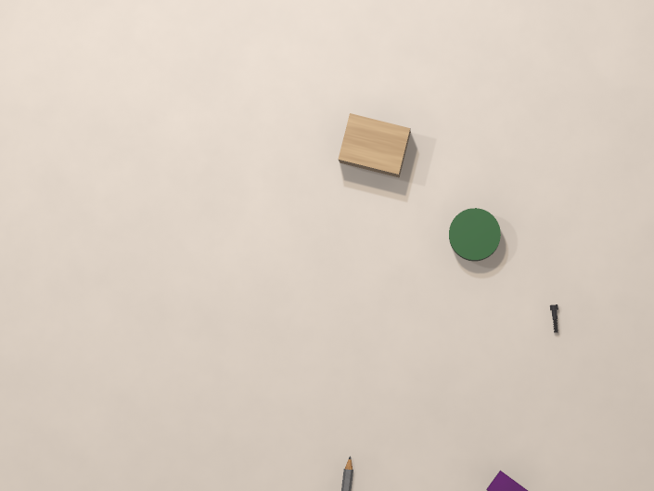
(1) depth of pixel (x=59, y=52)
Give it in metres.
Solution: 3.26 m
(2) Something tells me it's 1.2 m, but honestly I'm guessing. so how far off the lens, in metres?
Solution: 3.26 m
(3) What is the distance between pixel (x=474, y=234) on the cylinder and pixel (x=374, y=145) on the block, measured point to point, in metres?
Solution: 0.13 m
